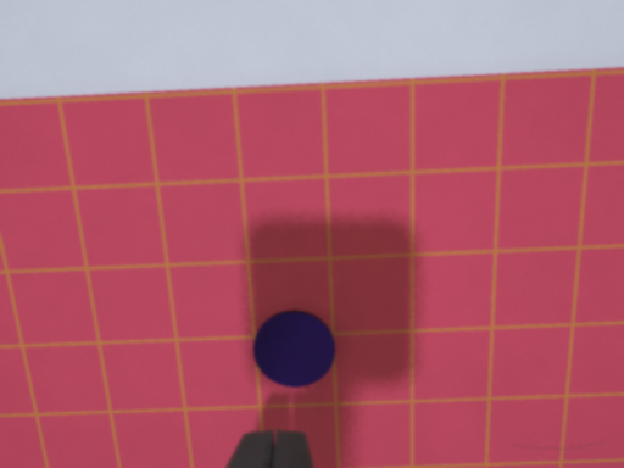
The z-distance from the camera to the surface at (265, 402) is 15cm.
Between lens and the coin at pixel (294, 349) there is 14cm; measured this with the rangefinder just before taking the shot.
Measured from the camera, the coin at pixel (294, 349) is 14cm away.
